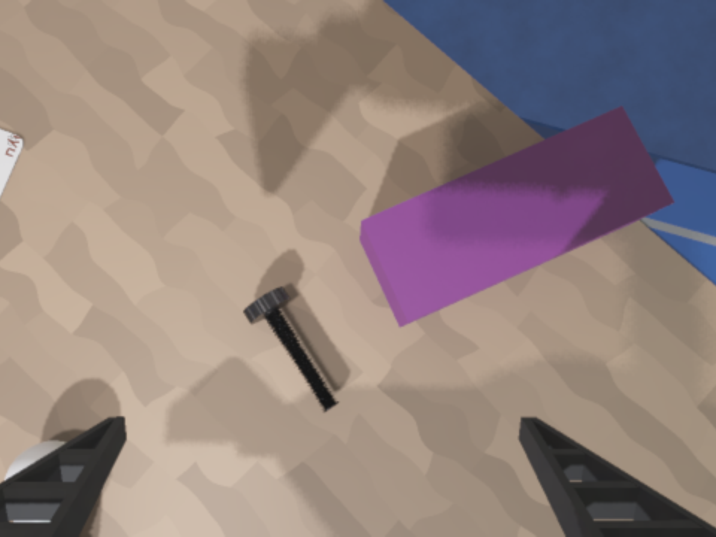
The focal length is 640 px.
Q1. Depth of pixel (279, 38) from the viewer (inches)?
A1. 8.4

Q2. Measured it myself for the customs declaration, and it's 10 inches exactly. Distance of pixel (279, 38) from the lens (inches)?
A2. 10

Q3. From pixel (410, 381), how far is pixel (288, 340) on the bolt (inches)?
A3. 1.9

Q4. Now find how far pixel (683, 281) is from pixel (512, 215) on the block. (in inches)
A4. 3.2

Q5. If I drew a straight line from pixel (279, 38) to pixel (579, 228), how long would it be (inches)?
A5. 5.4

